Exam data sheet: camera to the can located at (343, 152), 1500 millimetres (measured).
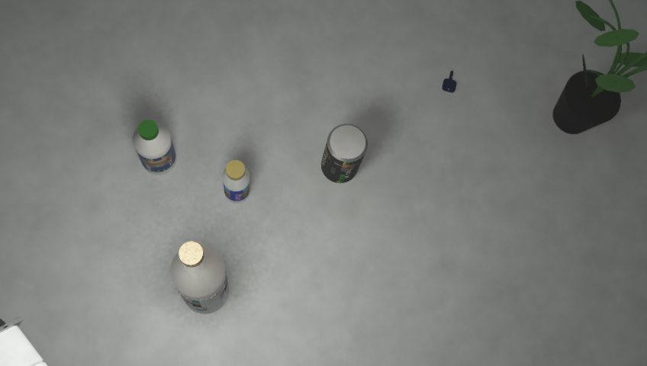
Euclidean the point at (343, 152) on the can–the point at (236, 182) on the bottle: 229 millimetres.
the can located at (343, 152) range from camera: 1500 millimetres.
